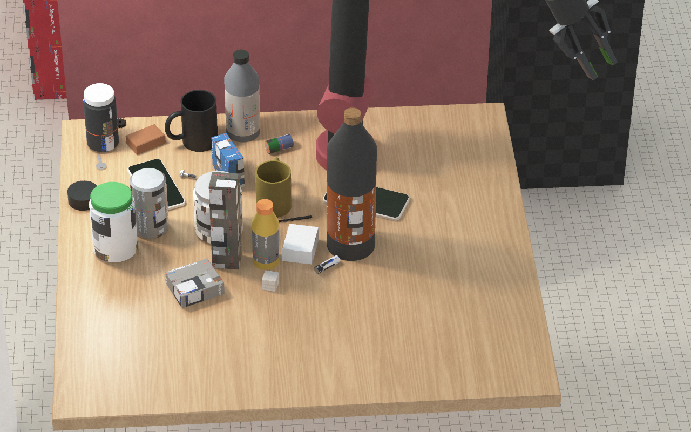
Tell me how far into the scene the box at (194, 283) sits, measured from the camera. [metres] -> ~4.07 metres
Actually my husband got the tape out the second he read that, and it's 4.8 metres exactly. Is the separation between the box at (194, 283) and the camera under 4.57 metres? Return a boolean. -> False
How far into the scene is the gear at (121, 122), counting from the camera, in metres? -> ~5.23 metres
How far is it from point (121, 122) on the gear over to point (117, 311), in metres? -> ~0.61 metres
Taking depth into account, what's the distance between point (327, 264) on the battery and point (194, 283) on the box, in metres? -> ~0.29 metres
